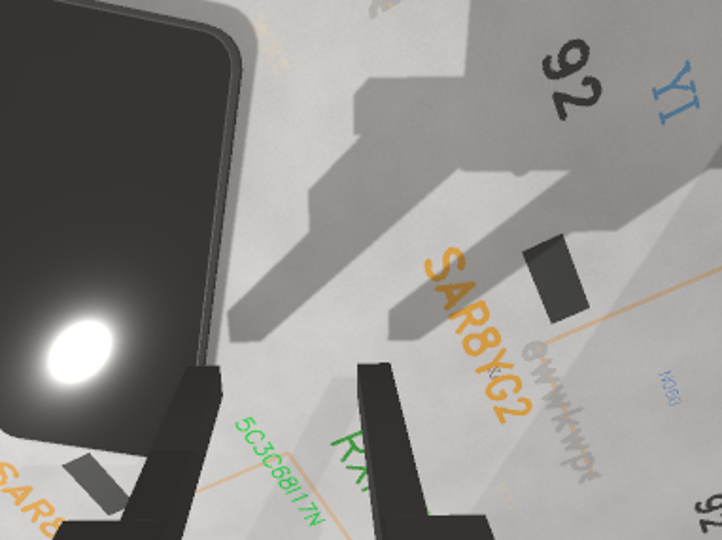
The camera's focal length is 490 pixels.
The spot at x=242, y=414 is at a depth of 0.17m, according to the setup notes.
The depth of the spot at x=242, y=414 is 0.17m.
